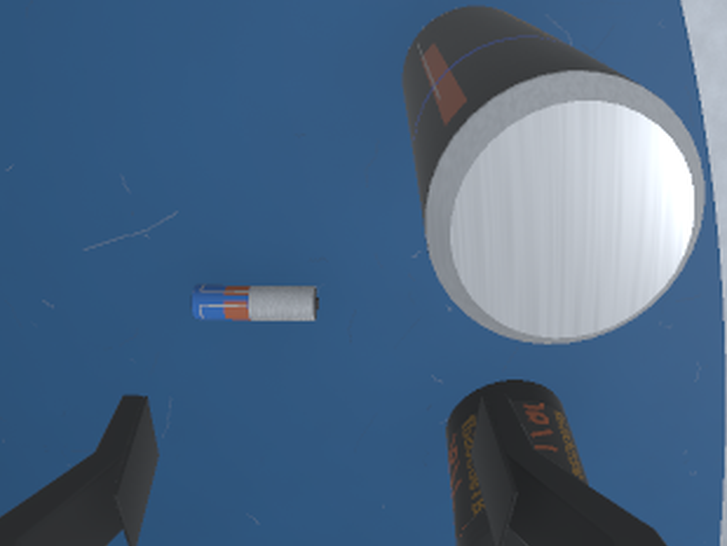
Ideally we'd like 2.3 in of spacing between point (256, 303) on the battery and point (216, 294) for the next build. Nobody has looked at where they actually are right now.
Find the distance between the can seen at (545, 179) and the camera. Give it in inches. 4.1
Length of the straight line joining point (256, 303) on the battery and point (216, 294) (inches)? 0.7
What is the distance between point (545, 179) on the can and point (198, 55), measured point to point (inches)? 6.5
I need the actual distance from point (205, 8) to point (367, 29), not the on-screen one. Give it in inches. 2.3
